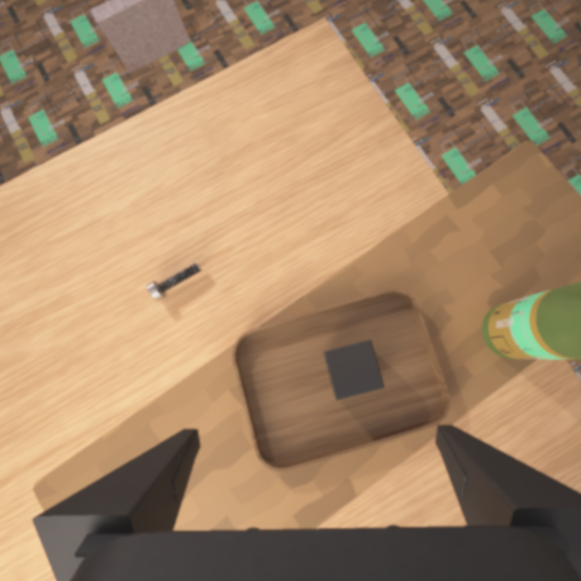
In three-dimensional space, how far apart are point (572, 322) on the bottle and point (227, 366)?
About 0.318 metres
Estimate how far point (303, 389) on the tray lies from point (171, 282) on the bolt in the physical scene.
About 0.188 metres
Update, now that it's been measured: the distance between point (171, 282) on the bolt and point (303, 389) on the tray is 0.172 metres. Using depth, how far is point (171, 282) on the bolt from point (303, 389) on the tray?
0.172 metres
